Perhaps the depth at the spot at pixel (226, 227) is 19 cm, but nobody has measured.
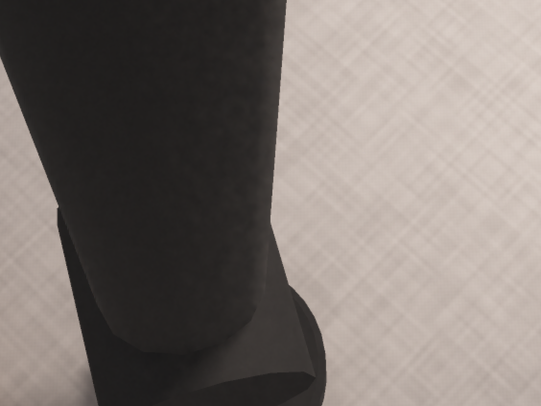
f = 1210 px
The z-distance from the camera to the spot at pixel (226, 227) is 35.6 cm.
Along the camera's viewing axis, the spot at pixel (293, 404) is 64.2 cm out.
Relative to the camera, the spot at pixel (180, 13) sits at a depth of 22.9 cm.
